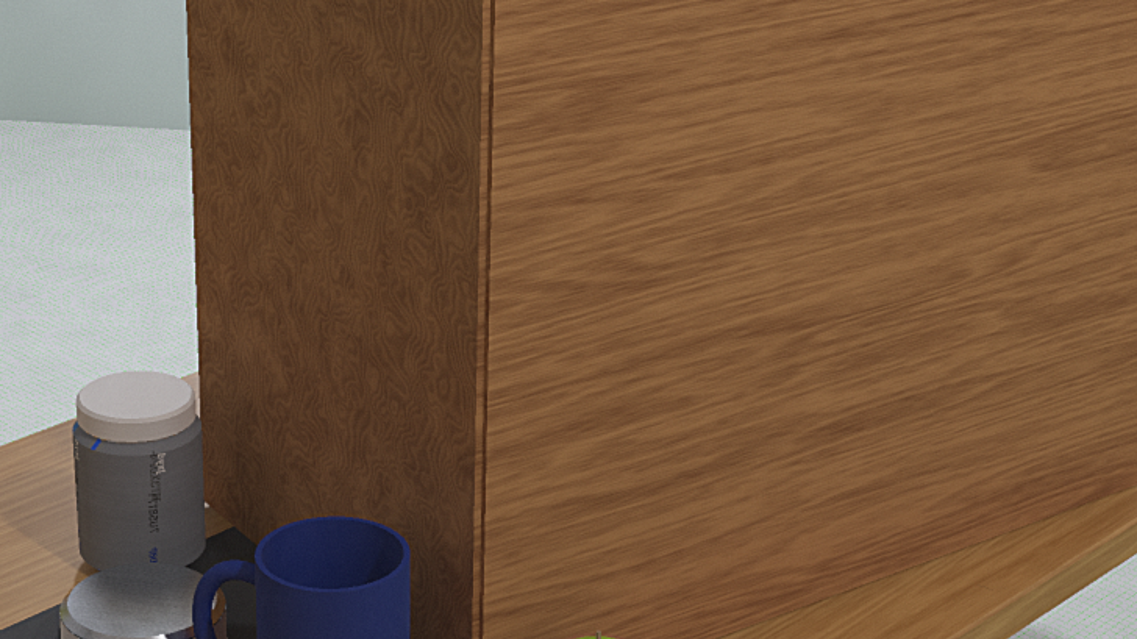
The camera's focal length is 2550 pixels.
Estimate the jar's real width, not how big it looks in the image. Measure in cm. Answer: 7 cm
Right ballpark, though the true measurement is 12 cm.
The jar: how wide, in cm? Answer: 12 cm
